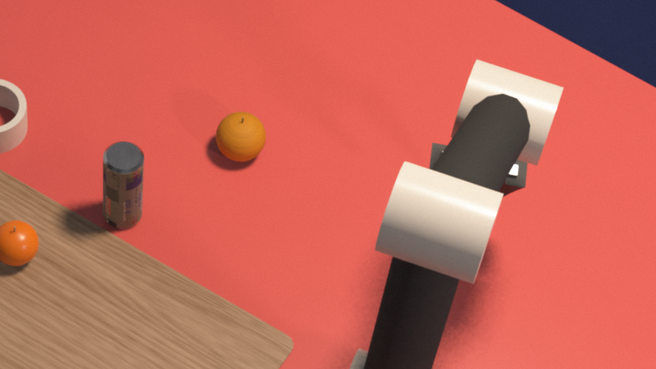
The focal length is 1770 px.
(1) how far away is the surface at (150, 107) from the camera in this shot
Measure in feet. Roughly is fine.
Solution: I'd say 8 feet.
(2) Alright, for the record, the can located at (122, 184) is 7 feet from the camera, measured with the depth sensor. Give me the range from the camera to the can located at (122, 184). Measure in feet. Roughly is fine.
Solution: From what you told me, 7 feet.
